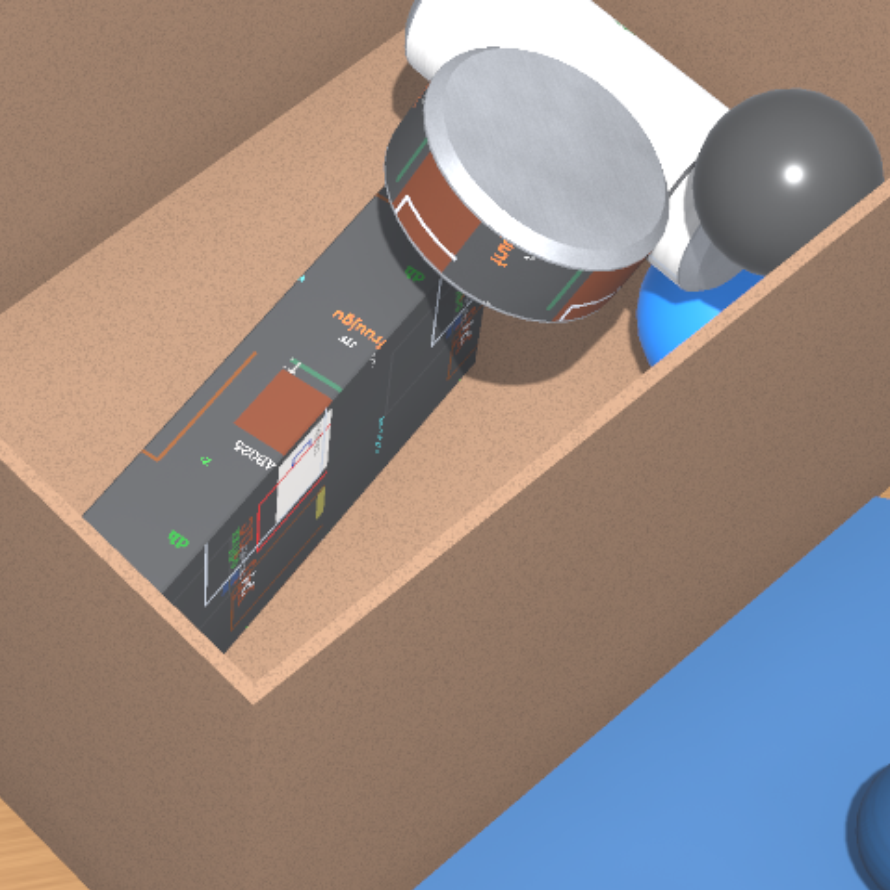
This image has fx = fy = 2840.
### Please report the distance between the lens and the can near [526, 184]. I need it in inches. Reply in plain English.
The depth of the can near [526, 184] is 33.2 in.

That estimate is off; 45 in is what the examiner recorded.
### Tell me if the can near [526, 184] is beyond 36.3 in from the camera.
yes

